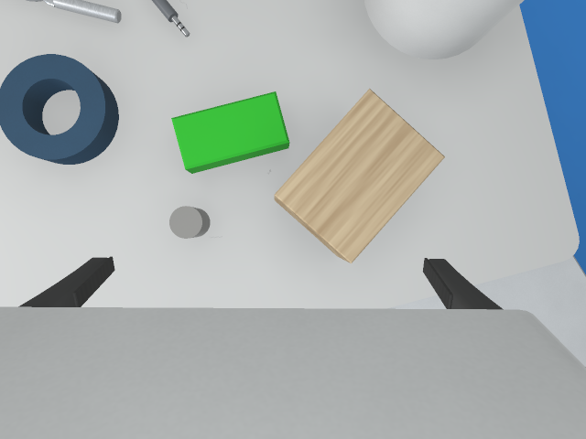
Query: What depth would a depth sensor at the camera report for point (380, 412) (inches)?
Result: 1.7 inches.
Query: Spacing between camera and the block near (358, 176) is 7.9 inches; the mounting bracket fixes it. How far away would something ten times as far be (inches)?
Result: 79 inches.
